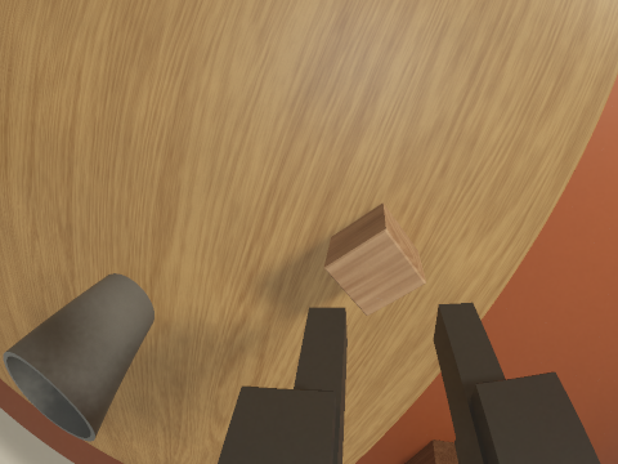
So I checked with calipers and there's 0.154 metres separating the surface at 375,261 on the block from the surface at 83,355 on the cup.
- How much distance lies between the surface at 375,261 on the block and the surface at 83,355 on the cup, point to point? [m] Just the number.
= 0.154
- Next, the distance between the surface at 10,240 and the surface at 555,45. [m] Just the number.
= 0.404
